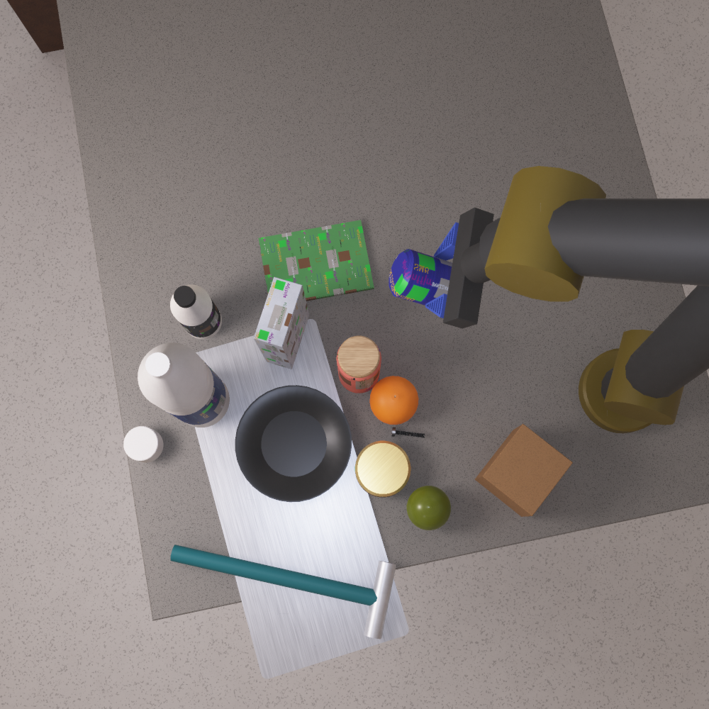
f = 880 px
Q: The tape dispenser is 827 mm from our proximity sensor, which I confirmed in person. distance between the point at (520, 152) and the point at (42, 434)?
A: 1497 mm
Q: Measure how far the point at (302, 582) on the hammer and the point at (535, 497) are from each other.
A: 367 mm
